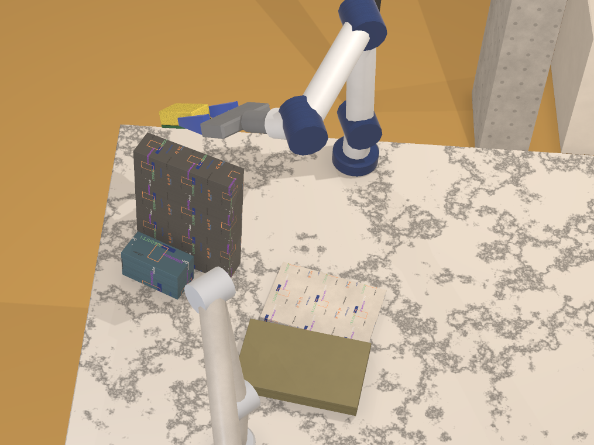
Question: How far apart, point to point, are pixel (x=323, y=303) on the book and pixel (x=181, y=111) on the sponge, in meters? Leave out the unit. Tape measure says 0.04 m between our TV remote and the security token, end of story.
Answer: 0.47

